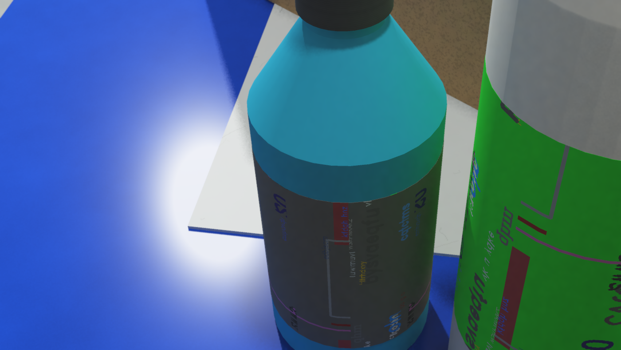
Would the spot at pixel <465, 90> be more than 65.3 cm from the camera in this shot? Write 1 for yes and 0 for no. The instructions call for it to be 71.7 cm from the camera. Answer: 0
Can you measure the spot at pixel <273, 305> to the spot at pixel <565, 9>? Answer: About 20 cm apart.
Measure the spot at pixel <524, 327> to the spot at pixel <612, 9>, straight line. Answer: 11.4 cm
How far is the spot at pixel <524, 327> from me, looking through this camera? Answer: Maybe 24.9 cm.
